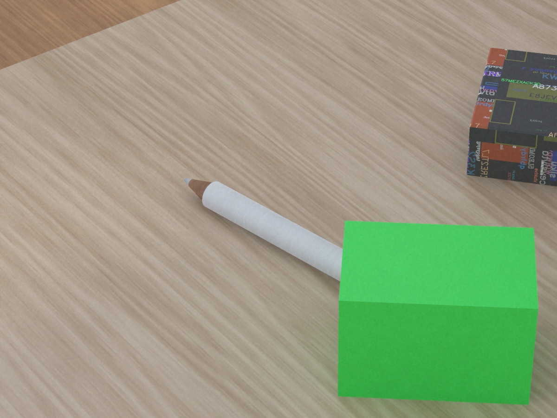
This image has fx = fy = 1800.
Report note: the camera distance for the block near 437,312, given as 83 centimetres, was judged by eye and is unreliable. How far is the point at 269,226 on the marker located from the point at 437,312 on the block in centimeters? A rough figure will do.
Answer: 13 centimetres
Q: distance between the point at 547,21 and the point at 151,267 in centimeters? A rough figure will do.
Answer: 29 centimetres
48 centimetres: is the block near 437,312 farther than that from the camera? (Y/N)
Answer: Y
